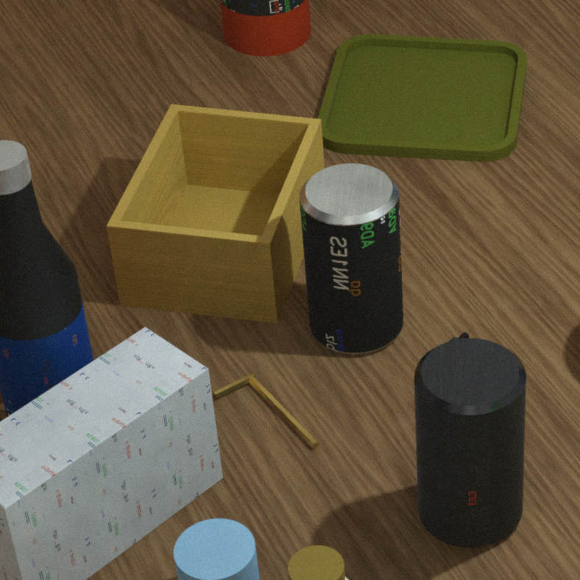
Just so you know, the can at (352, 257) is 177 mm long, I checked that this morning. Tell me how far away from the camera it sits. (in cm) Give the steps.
Real span: about 17.7 cm (your figure)
Edge pixels: (348, 163), (354, 353)
Span in the image = sqrt((354 - 348)^2 + (353 - 163)^2) = 190 px
Focal length: about 1770 px
Depth = focal length * real span / span in the image = 1770 * 17.7 / 190 = 164.9 cm
